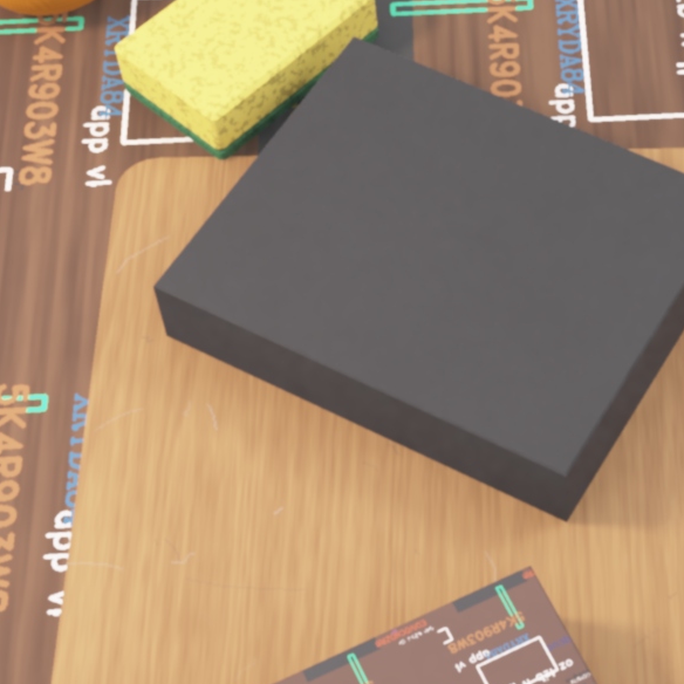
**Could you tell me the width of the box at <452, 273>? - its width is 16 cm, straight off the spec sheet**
16 cm

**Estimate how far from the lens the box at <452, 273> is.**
73.1 cm

